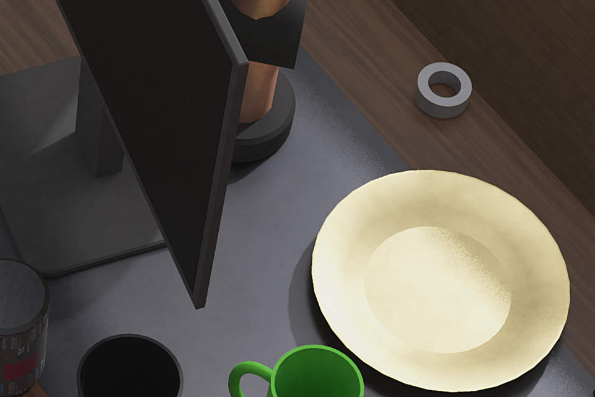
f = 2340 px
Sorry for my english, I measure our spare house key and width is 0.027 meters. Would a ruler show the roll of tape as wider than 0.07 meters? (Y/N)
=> N
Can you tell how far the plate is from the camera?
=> 2.1 meters
